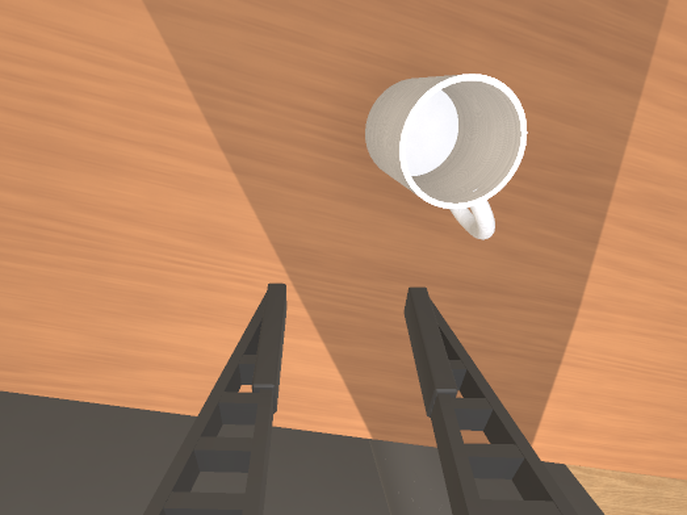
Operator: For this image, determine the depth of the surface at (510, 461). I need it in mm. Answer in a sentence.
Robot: The depth at the surface at (510, 461) is 88 millimetres.
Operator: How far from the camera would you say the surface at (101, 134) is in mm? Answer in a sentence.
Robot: The surface at (101, 134) is at a depth of 251 millimetres.
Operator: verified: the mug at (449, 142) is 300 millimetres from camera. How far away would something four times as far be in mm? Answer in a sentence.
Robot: That comes to 1200 millimetres.
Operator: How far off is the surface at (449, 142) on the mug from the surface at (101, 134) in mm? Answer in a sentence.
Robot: Measured point to point, the surface at (449, 142) on the mug and the surface at (101, 134) are 234 millimetres apart.
